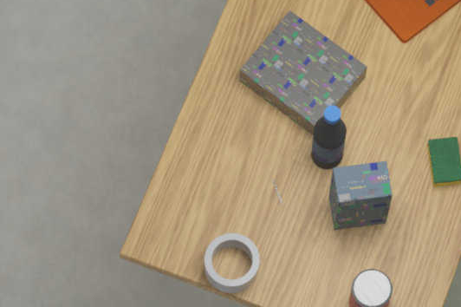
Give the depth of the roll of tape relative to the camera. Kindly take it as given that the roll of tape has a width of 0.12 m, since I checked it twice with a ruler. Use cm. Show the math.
Real size = 12.0 cm (given)
Edge pixels: (204, 263), (258, 263)
Apparent size = 258 − 204 = 54 px
Focal length ≈ 2350 px
Distance from the camera = focal length × real size ÷ apparent size = 2350 × 12.0 ÷ 54 = 522.2 cm
